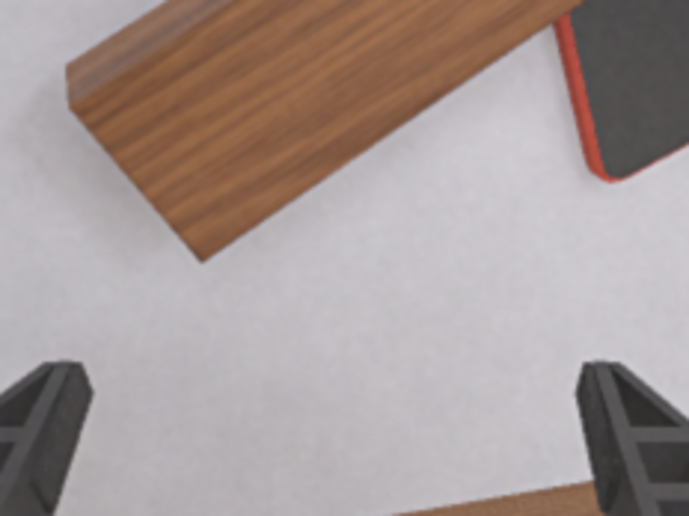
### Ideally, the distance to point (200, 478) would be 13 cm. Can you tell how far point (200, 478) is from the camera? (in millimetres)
around 258 mm

